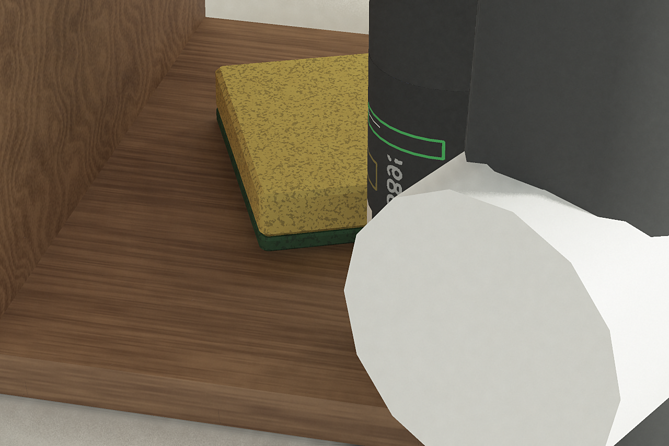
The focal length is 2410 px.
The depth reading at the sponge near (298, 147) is 93.3 centimeters.
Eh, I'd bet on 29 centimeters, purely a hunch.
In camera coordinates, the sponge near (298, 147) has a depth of 93.3 centimeters.
